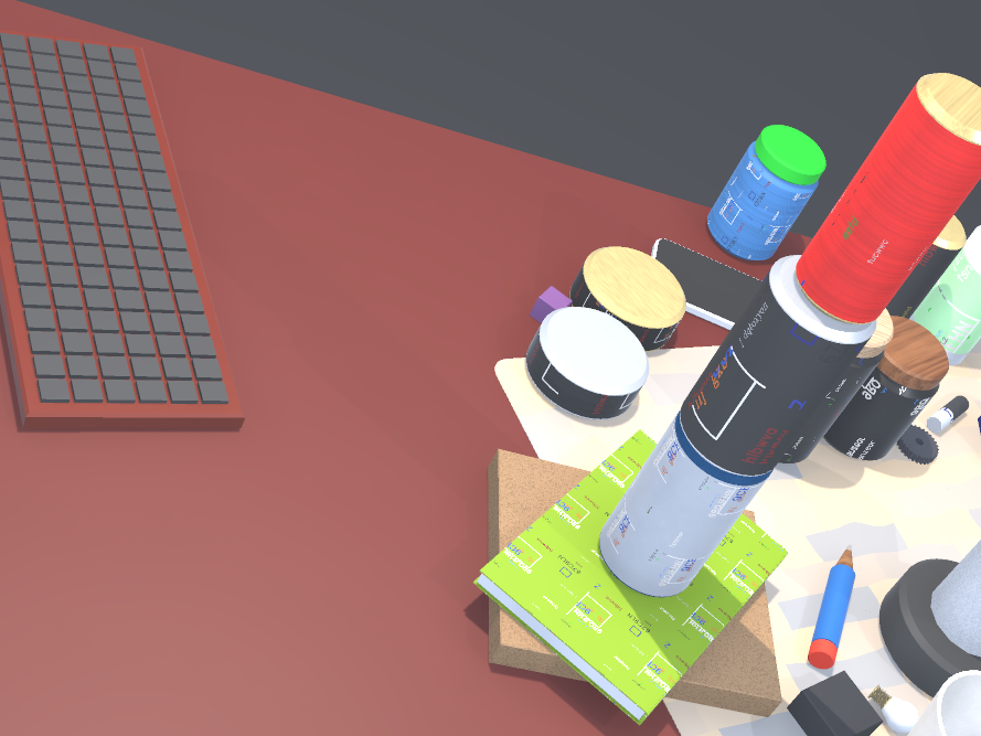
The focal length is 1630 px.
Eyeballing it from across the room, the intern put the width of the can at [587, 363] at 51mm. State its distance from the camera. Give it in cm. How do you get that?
Physical size ~ 8.3 cm
Opposite edges: (537, 332), (637, 394)
Size in pixels = sqrt((637 - 537)**2 + (394 - 332)**2) = 118 px
Depth = focal length * physical size / size in pixels = 1630 * 8.3 / 118 = 114.7 cm
